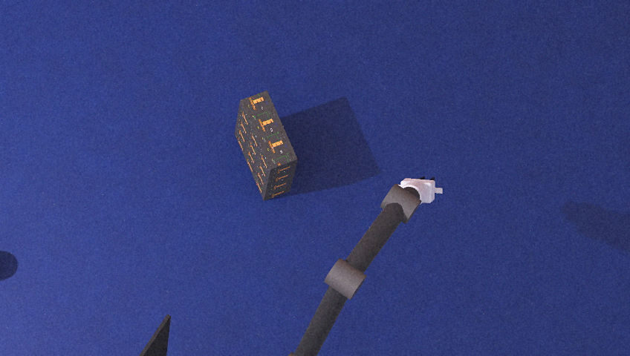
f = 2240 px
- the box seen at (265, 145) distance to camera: 4.64 m
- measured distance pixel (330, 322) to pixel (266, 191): 0.53 m
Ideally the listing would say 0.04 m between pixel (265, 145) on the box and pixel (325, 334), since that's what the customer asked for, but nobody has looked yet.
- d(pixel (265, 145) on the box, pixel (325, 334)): 0.49 m
